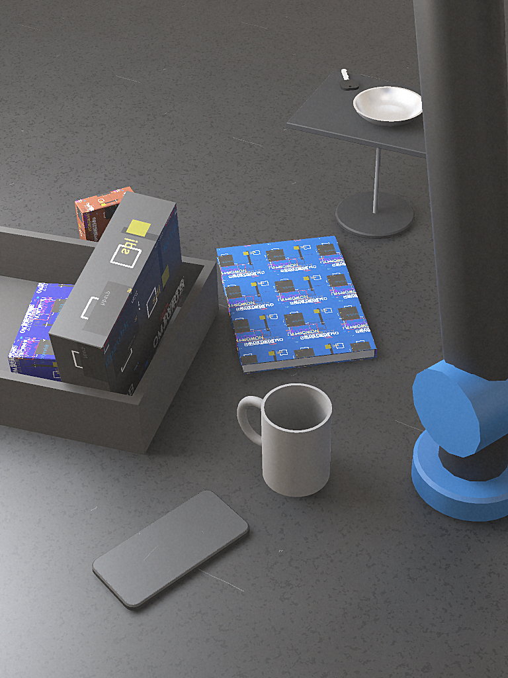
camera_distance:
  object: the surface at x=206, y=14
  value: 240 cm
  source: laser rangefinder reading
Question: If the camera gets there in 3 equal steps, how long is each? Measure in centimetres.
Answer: 80

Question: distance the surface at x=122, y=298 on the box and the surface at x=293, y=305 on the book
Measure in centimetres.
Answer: 34.3

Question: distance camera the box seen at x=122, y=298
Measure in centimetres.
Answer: 133.1

